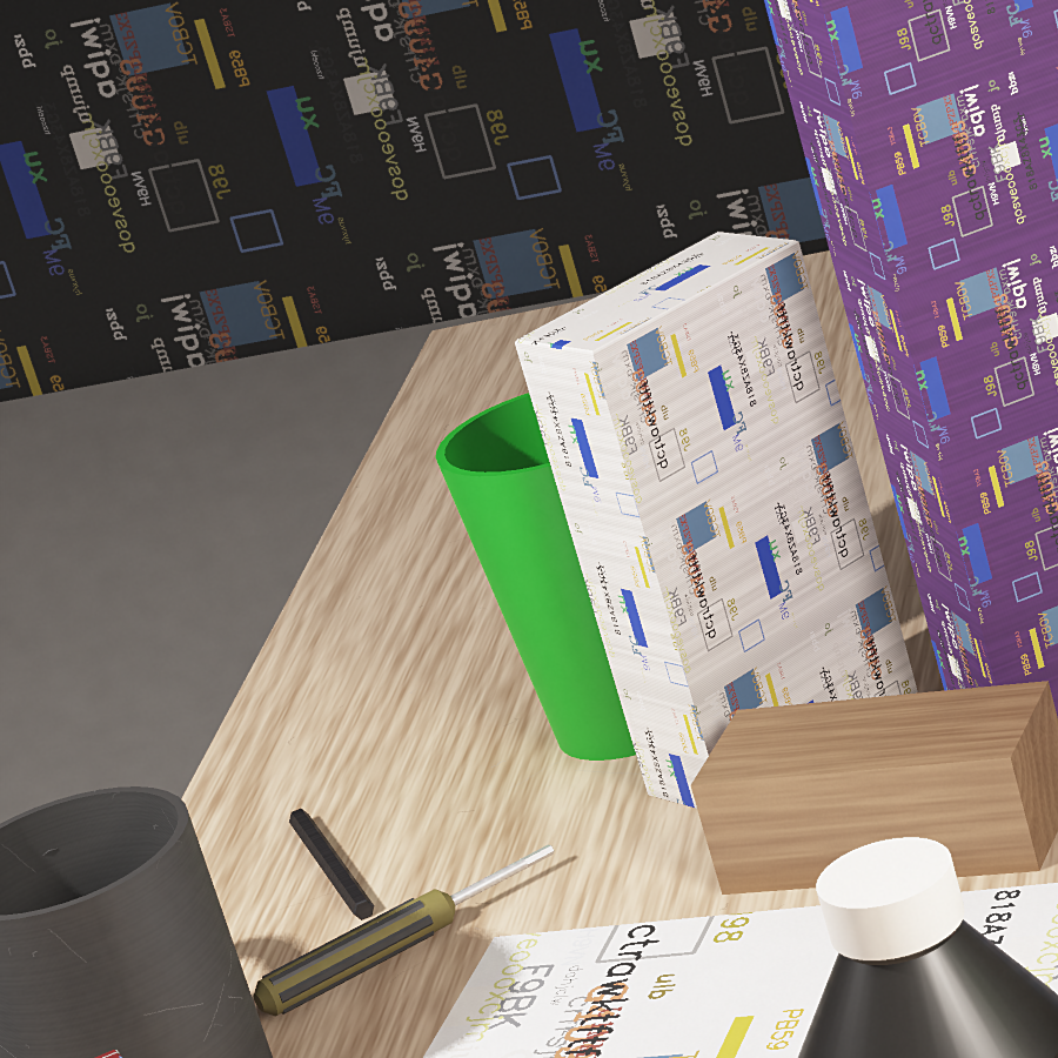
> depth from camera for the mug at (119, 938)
roughly 1103 mm
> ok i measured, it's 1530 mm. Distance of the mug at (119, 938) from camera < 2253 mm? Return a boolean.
true
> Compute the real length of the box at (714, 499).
roughly 198 mm
